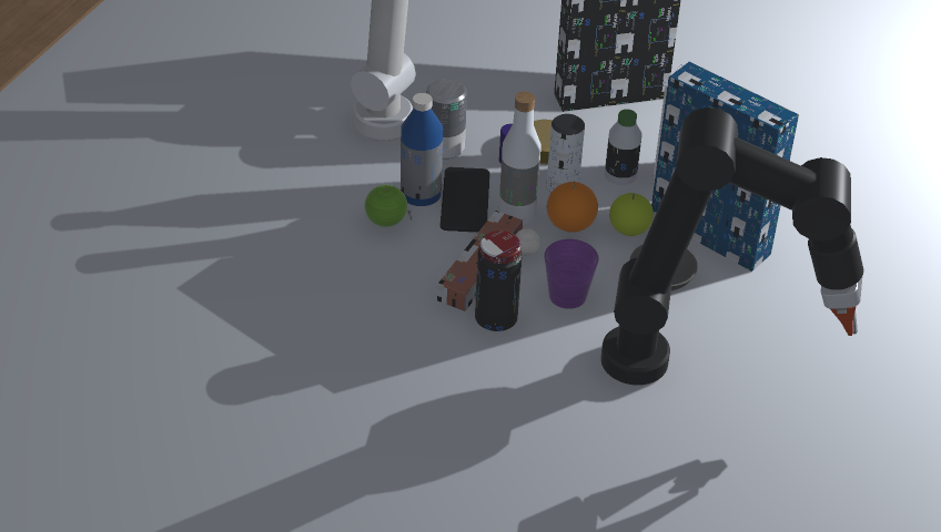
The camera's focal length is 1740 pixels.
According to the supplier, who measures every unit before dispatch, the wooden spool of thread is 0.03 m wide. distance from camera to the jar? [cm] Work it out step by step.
Real size ≈ 6.4 cm
Edge pixels: (476, 279), (520, 282)
Apparent size = √((520 − 476)² + (282 − 279)²) = 44 px
Depth = focal length × real size ÷ apparent size = 1740 × 6.4 ÷ 44 = 253.1 cm
